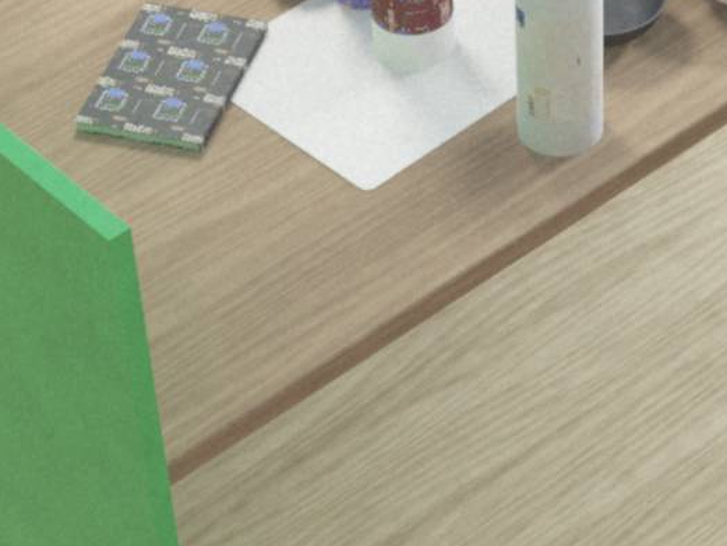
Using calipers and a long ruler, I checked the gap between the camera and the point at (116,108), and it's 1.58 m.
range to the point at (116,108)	1.58 m
